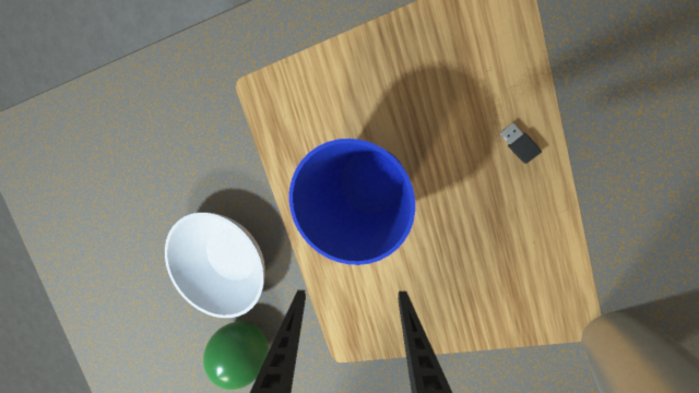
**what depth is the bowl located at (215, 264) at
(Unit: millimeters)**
About 372 mm.

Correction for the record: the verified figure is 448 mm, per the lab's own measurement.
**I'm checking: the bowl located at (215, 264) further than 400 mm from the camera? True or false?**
True.

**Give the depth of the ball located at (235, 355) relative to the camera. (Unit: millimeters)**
About 394 mm.

